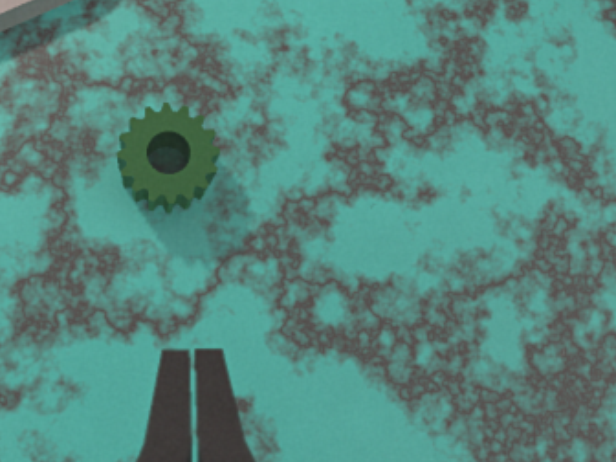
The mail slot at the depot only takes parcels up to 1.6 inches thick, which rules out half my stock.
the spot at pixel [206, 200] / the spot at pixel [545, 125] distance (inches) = 5
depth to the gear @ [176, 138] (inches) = 9.1
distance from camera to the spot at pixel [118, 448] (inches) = 9
